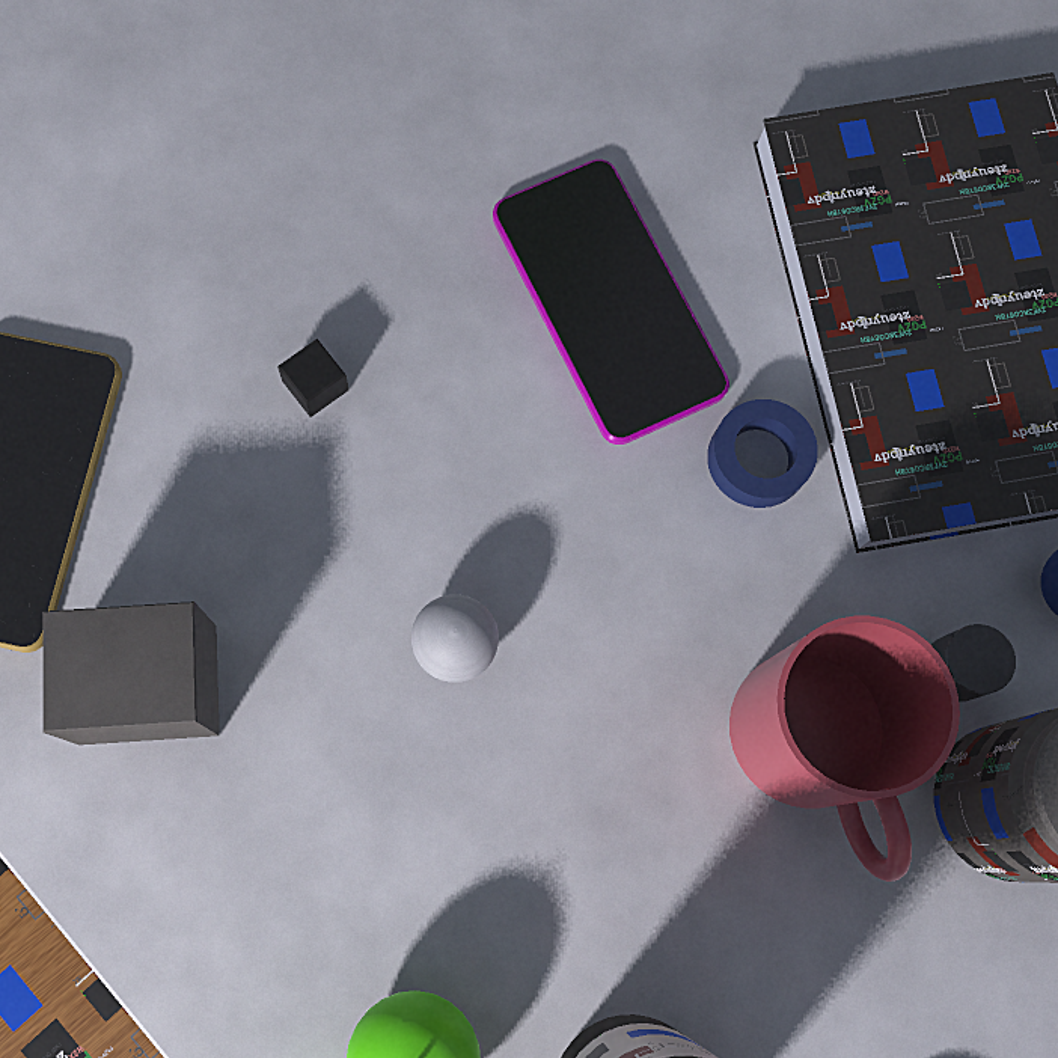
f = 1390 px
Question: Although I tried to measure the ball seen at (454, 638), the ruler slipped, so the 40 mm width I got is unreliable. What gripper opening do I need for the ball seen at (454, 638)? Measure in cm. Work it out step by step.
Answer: Depth ~ 66.2 cm
Edges: (424, 607), (485, 668)
Apparent size = sqrt((485 - 424)**2 + (668 - 607)**2) = 86 px
Actual size = depth * apparent size / focal length = 66.2 * 86 / 1390 = 4.1 cm
